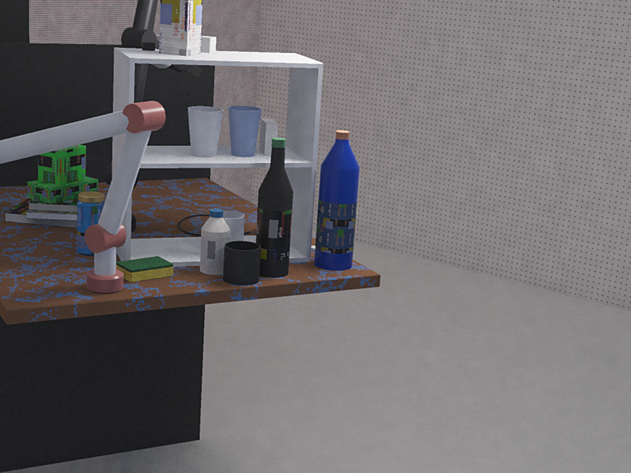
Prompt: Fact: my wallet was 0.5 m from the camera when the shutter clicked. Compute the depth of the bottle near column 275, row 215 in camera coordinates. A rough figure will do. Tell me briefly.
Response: Roughly 2.3 m from the viewpoint.

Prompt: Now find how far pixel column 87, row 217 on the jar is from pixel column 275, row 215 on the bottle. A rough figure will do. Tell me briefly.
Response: About 0.4 m.

